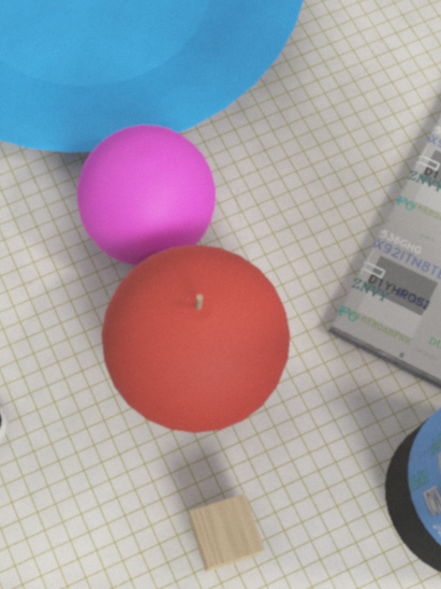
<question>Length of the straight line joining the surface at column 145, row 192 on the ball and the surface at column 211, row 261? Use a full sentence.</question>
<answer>A straight line from the surface at column 145, row 192 on the ball to the surface at column 211, row 261 would be 4.7 centimeters long.</answer>
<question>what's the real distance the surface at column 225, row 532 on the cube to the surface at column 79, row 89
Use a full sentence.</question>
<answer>As the crow flies, the surface at column 225, row 532 on the cube to the surface at column 79, row 89 is 25.1 centimeters.</answer>
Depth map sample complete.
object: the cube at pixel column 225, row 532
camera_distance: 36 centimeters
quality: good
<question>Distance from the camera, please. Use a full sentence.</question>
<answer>The camera is separated from the cube at pixel column 225, row 532 by 36 centimeters.</answer>
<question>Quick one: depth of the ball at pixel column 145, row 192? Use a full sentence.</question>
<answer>The depth of the ball at pixel column 145, row 192 is 37.8 centimeters.</answer>
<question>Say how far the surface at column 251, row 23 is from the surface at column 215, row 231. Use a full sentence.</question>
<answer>The distance from the surface at column 251, row 23 to the surface at column 215, row 231 is 12.2 centimeters.</answer>
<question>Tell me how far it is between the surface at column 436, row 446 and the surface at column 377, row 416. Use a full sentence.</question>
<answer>The surface at column 436, row 446 and the surface at column 377, row 416 are 8.5 centimeters apart.</answer>
